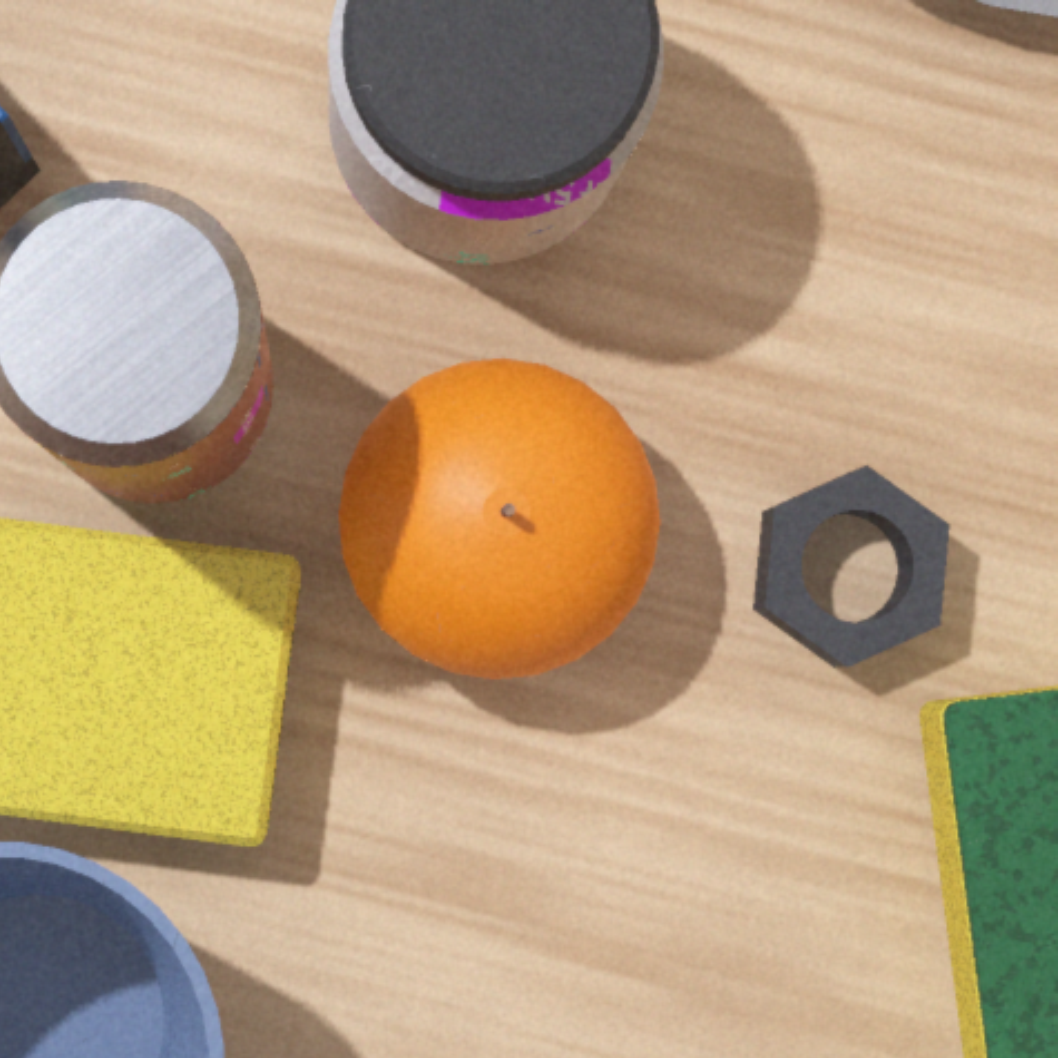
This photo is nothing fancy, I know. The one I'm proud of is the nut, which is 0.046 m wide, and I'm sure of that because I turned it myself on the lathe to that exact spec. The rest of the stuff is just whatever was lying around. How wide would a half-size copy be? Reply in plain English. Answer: Going by the figure you gave, it's 0.023 m.
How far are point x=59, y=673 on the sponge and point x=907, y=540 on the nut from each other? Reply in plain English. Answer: I get 0.187 m.
